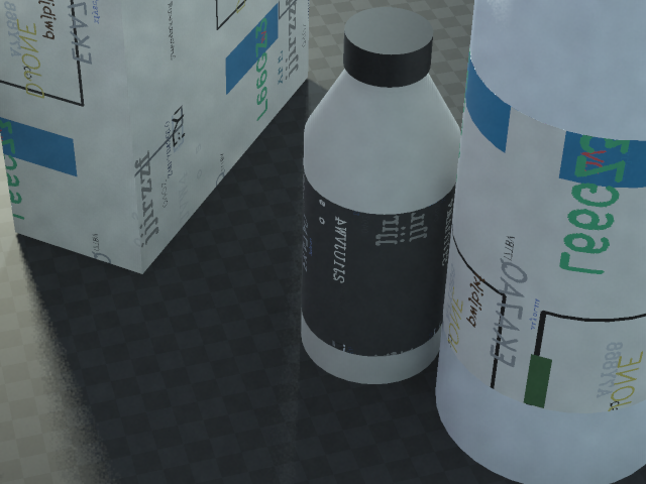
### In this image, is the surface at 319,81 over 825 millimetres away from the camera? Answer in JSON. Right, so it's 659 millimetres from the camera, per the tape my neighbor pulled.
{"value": false}

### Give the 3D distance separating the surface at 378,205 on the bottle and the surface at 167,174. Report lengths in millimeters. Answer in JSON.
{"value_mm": 117}

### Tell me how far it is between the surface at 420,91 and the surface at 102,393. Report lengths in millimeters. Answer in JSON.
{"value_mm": 156}

